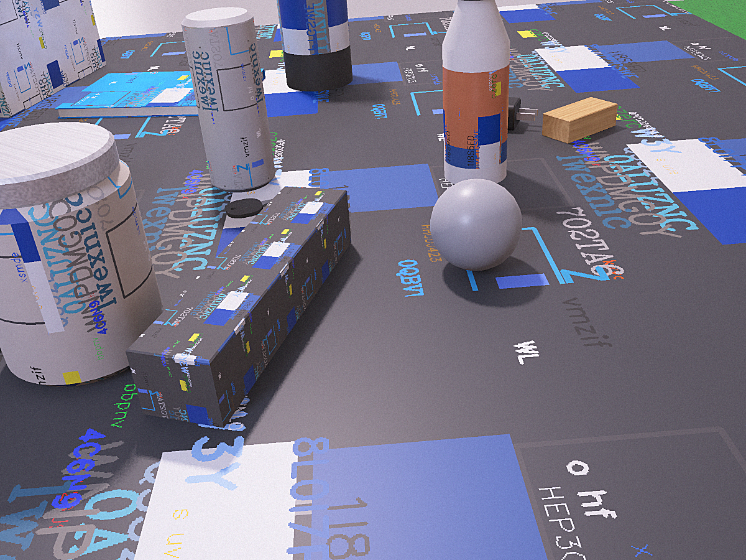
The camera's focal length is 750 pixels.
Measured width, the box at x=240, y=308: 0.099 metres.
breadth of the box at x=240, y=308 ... 0.099 metres
